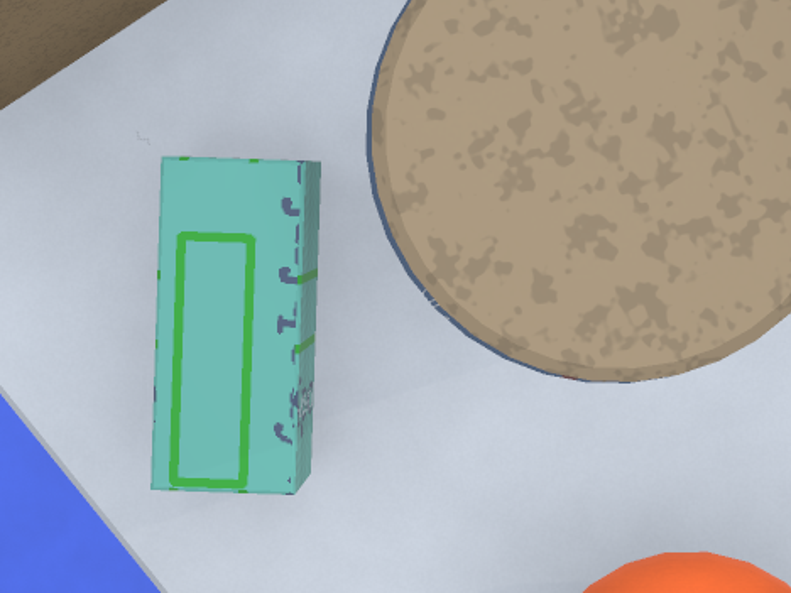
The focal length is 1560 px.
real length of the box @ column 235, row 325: 0.069 m.
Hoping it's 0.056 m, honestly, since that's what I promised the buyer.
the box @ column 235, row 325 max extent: 0.069 m.
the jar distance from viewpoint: 0.195 m.
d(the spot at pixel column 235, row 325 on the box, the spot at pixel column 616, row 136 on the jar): 0.15 m.
